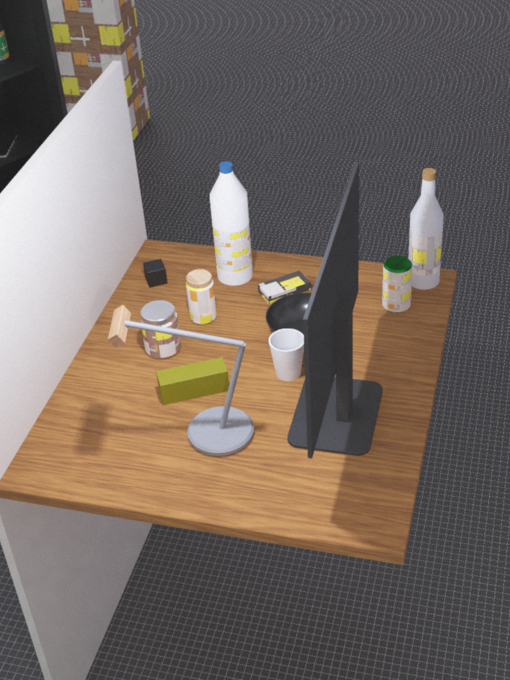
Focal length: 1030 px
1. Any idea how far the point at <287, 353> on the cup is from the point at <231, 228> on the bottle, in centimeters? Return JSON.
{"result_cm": 40}
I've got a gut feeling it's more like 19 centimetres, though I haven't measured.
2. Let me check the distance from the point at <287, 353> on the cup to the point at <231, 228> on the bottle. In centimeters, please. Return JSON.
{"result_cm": 40}
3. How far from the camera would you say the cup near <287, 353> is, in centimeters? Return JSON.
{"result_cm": 218}
